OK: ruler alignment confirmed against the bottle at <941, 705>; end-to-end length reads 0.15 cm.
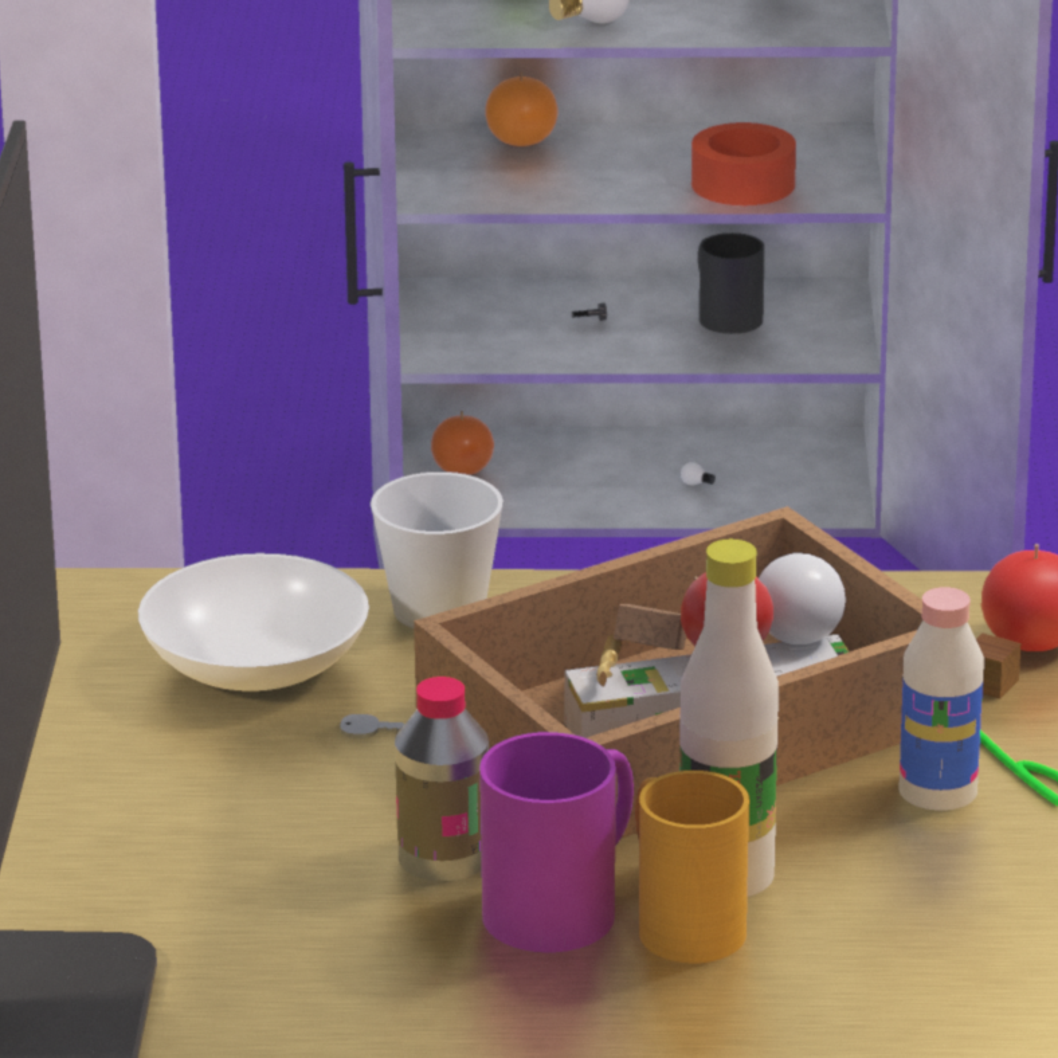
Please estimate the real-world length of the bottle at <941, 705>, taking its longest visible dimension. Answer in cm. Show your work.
0.15 cm can't be right, so I'll go by the picture.
Distance ≈ 280.9 cm
Edge pixels: (937, 809), (946, 589)
Size in the image = √((946 - 937)² + (809 - 589)²) = 220 px
Focal length ≈ 4400 px
Real size = distance × size in the image / focal length = 280.9 × 220 / 4400 = 14.0 cm
